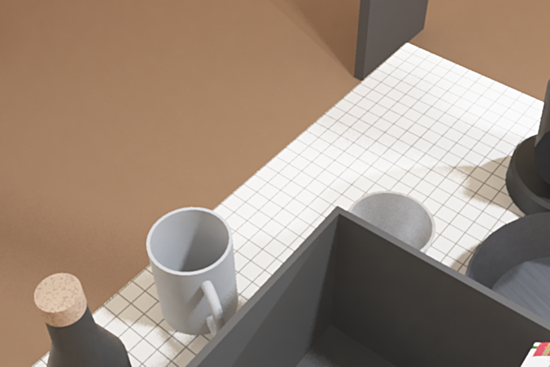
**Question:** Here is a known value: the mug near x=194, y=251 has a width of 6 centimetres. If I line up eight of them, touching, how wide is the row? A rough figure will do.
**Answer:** 48 centimetres.

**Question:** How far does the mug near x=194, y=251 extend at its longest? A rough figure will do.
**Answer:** 10 centimetres.

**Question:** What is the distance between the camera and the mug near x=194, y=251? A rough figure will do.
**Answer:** 59 centimetres.

